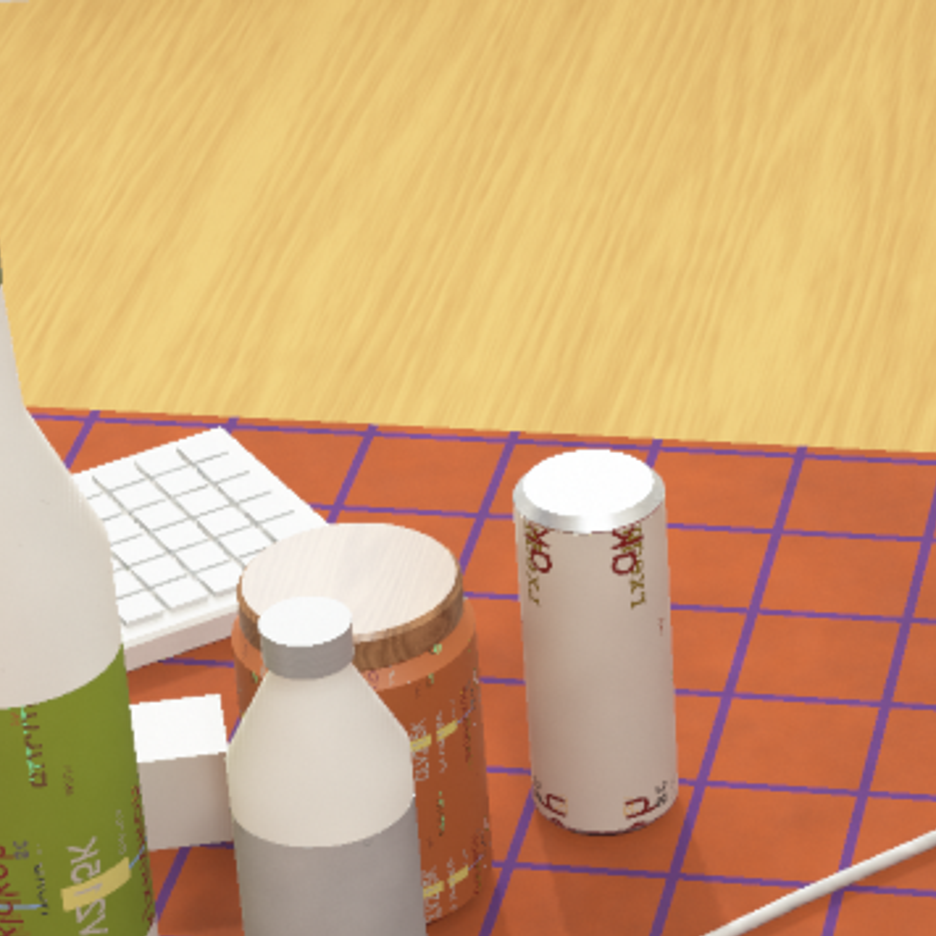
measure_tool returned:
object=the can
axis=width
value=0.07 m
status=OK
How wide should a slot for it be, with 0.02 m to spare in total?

It works out to 0.09 m.

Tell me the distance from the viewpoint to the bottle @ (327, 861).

2.16 m.

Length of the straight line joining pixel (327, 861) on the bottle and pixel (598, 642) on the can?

Straight line: 0.23 m.

